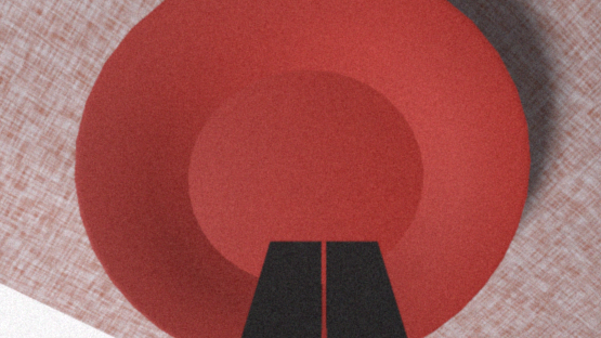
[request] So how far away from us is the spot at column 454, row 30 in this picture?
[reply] 17.2 cm
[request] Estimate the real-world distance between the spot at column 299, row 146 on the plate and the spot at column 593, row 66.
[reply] 15.7 cm
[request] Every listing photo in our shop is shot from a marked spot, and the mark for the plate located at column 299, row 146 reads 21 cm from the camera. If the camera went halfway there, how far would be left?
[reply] 10.5 cm
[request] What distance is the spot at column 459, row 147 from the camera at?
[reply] 20.5 cm
